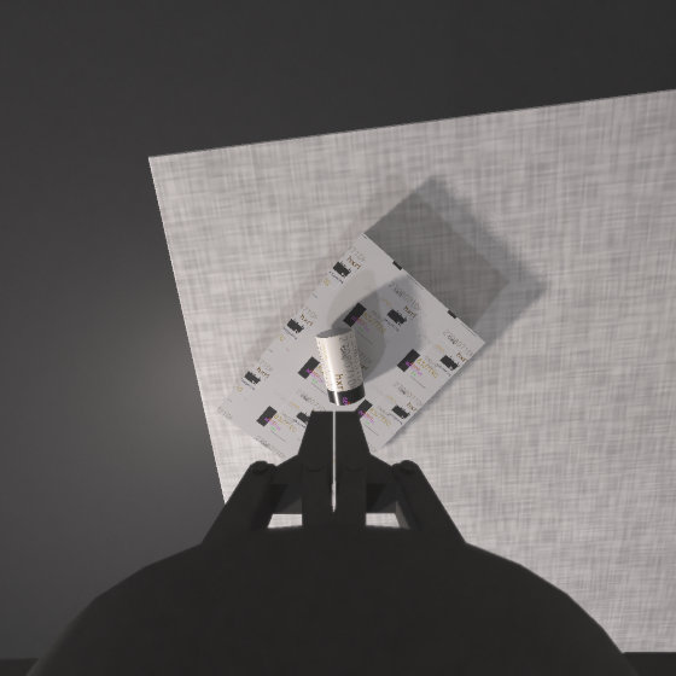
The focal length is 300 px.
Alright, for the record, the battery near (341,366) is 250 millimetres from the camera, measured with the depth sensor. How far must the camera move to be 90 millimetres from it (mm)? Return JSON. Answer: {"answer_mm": 160}
